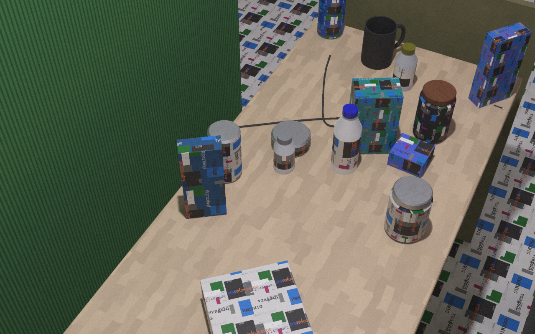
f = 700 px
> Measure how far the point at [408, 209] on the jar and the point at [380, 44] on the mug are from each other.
1.7 feet
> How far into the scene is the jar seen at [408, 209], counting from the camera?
4.2 feet
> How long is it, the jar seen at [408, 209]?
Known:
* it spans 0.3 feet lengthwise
0.3 feet
